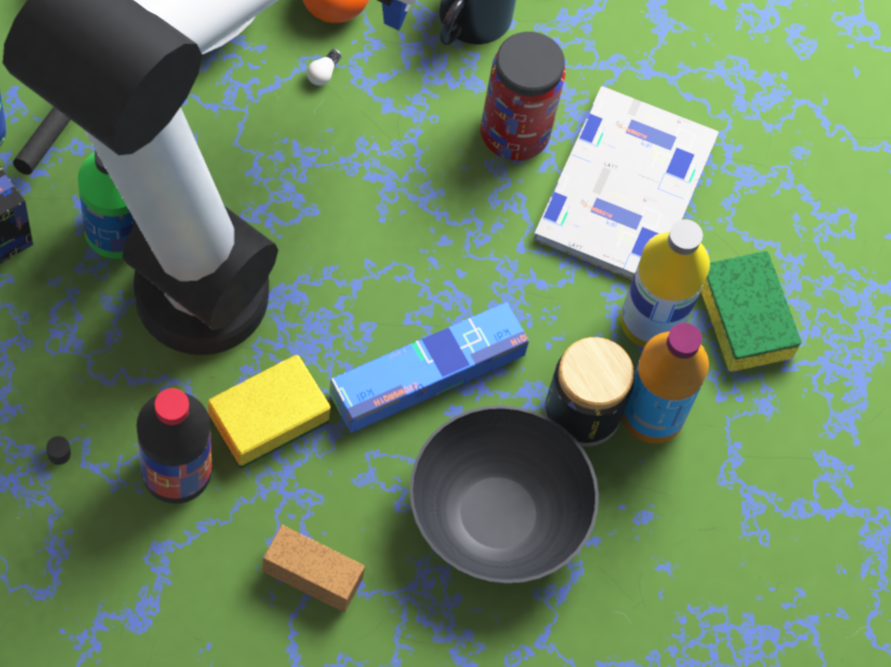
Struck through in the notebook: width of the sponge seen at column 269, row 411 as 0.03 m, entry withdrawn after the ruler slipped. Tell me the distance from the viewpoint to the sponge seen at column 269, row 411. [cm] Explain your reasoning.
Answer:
Physical size ≈ 7.2 cm
Edges: (251, 378), (286, 444)
Size in the image = √((286 - 251)² + (444 - 378)²) = 75 px
Focal length ≈ 2290 px
Depth = focal length · physical size / size in the image = 2290 · 7.2 / 75 = 219.8 cm
